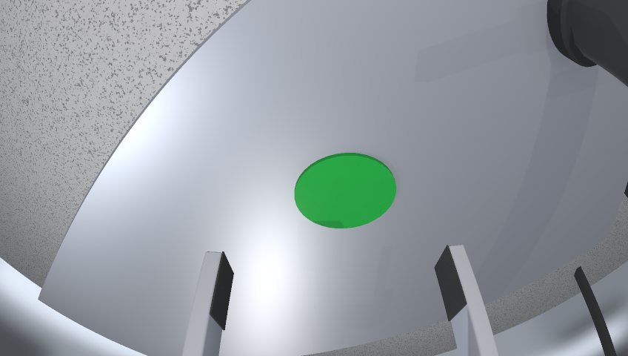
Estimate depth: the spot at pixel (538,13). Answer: 14.5 cm
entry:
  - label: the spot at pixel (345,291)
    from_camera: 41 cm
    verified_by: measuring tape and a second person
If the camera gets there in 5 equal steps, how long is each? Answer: 8.2 cm
